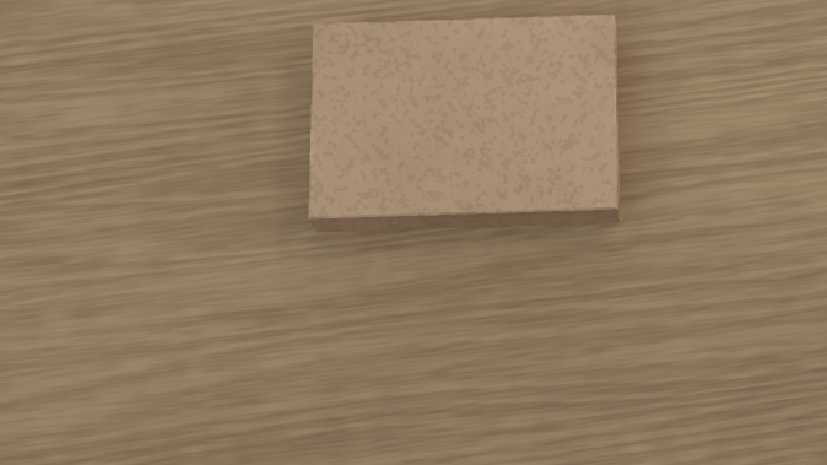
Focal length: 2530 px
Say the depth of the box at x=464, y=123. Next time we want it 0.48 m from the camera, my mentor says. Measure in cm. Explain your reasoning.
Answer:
Actual size ≈ 12.6 cm
Edges: (310, 128), (617, 118)
Size in pixels = √((617 − 310)² + (128 − 118)²) = 307 px
Distance = focal length × actual size / size in pixels = 2530 × 12.6 / 307 = 103.8 cm
